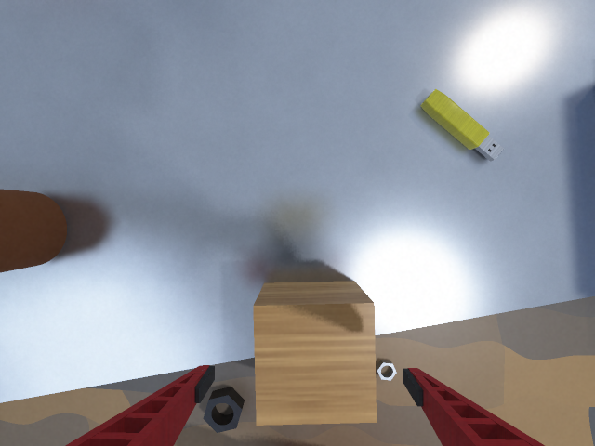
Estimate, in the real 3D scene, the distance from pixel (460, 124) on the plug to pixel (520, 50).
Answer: 2.3 inches
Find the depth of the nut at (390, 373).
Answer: 8.1 inches
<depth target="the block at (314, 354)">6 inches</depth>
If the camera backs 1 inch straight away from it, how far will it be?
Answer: 7 inches
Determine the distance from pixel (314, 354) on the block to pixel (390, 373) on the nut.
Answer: 2.9 inches
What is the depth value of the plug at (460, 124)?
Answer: 7.5 inches
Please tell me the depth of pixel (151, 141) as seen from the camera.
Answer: 7.9 inches
